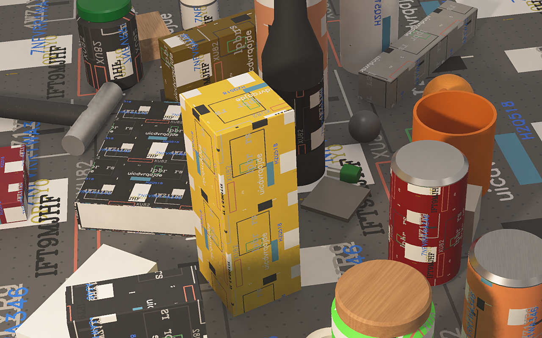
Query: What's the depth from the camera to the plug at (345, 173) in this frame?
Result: 1.055 metres.
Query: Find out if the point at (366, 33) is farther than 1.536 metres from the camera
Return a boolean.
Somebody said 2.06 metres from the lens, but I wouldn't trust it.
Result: False.
